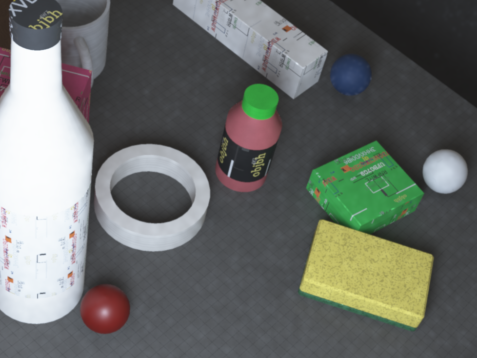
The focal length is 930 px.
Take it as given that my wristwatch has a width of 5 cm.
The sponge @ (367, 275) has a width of 7 cm.
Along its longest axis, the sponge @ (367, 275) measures 11 cm.
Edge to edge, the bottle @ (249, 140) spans 5 cm.
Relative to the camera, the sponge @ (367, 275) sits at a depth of 80 cm.
